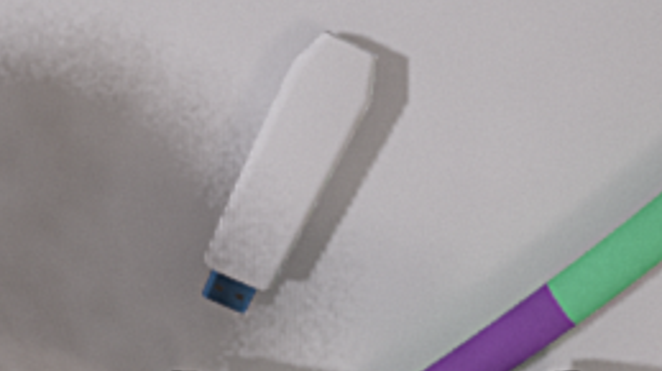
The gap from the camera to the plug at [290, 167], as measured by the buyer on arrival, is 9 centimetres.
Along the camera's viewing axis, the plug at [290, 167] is 9 centimetres out.
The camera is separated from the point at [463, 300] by 10 centimetres.
